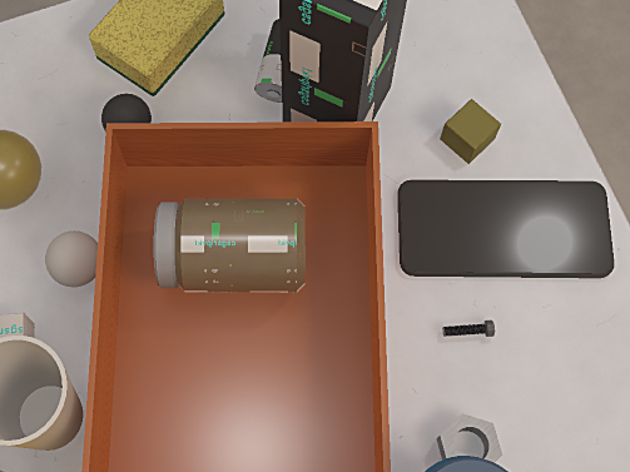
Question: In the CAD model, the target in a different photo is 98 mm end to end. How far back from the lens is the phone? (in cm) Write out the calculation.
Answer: True size ≈ 16.0 cm
Endpoints: (398, 229), (610, 229)
Size in the image = 610 − 398 = 212 px
Focal length ≈ 1030 px
Depth = focal length × true size ÷ size in the image = 1030 × 16.0 ÷ 212 = 77.7 cm
